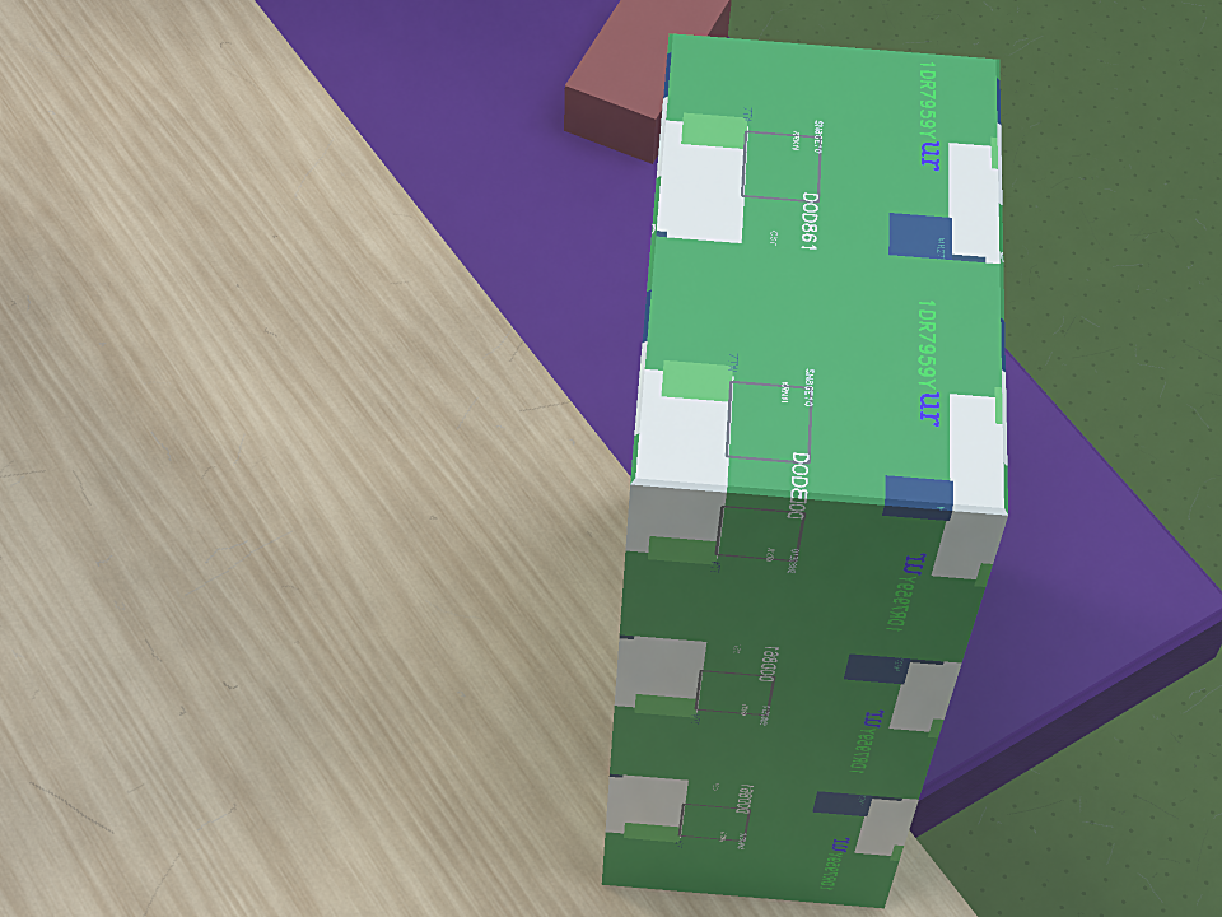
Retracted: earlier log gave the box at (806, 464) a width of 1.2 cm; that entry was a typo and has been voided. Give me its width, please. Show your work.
Distance ~ 39.3 cm
Endpoints: (633, 459), (1007, 489)
Size in the image = sqrt((1007 - 633)**2 + (489 - 459)**2) = 375 px
Focal length ~ 2410 px
Real size = distance * size in the image / focal length = 39.3 * 375 / 2410 = 6.1 cm
